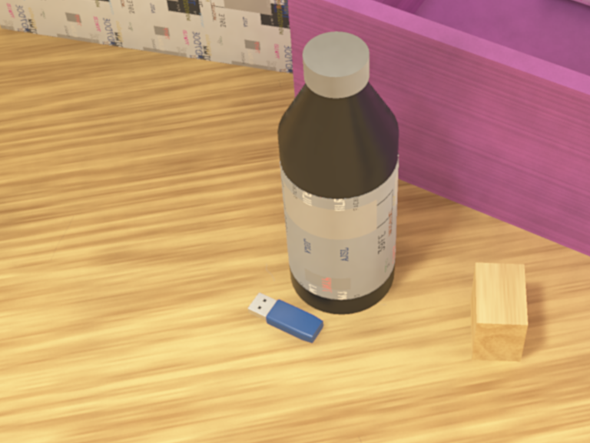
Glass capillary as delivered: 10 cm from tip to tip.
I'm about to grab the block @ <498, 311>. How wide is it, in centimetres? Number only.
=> 2.8
